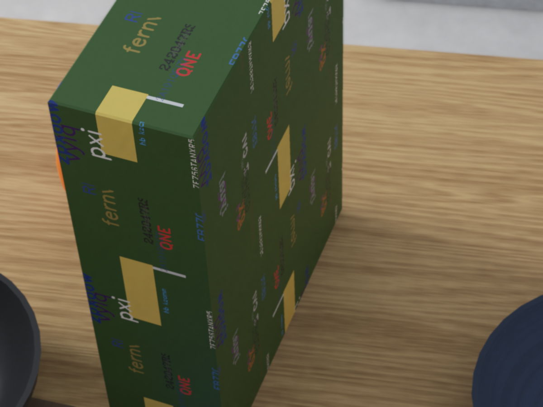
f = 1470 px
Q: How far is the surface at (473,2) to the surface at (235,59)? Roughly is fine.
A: approx 1.64 meters
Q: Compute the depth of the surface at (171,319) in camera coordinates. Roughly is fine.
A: I'd estimate 0.63 meters.
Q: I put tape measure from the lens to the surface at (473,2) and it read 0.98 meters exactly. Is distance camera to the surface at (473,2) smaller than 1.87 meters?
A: Yes.
